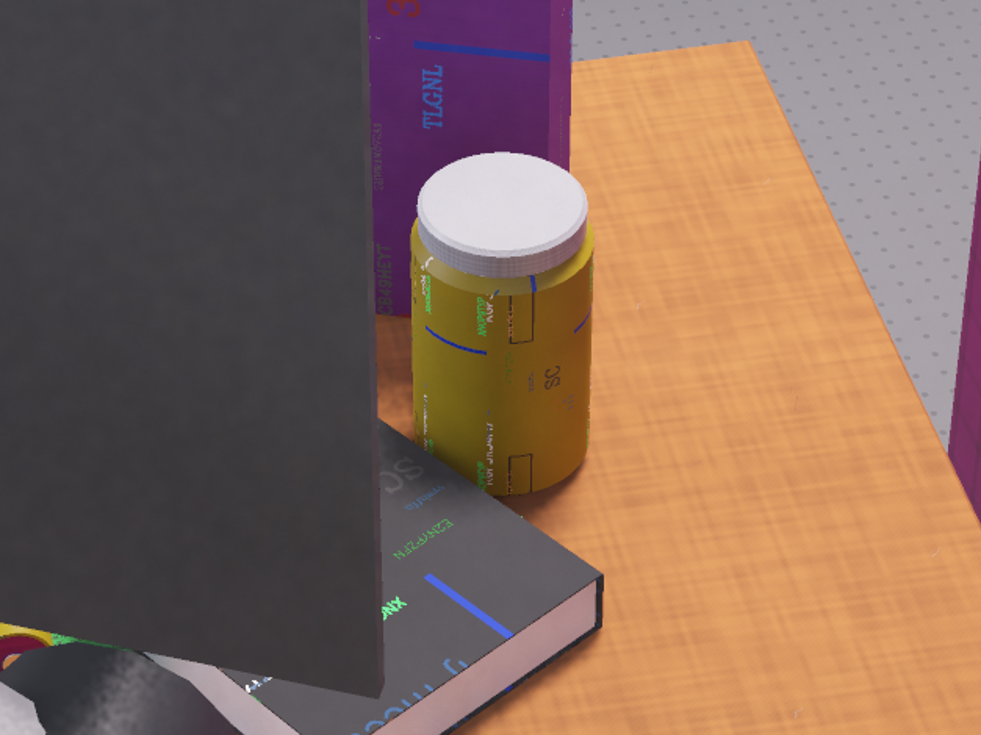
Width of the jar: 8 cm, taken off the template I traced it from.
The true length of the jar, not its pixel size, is 16 cm.
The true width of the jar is 8 cm.
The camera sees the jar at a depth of 151 cm.
